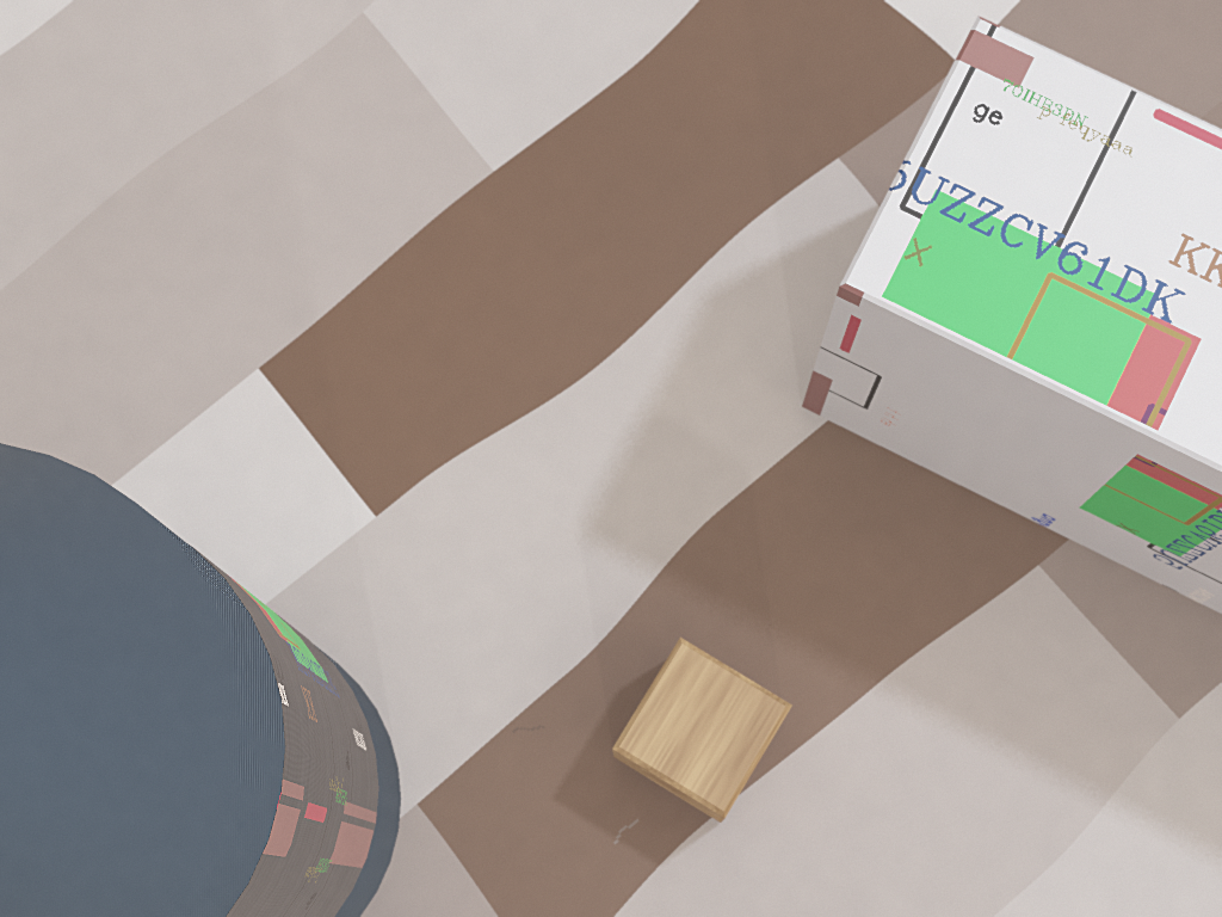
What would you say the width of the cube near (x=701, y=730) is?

2.6 centimeters

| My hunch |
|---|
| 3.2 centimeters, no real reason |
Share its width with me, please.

2.6 centimeters

